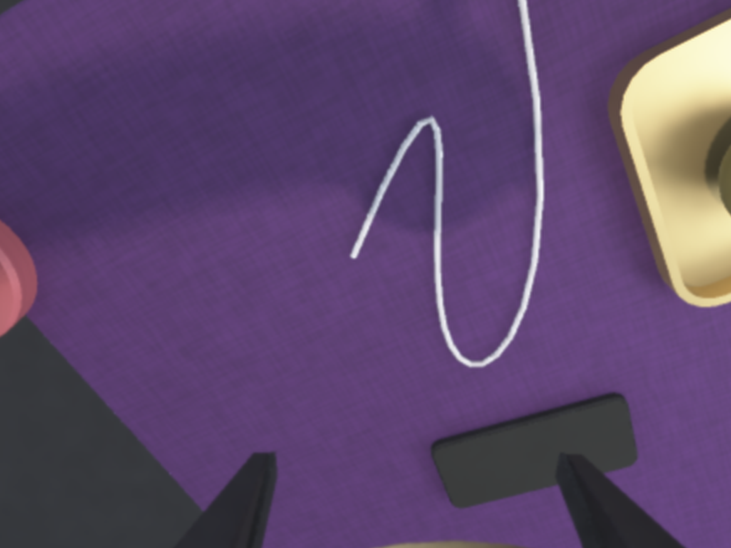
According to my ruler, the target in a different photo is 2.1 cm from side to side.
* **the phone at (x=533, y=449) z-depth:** 39.3 cm.
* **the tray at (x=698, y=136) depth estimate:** 29.6 cm.
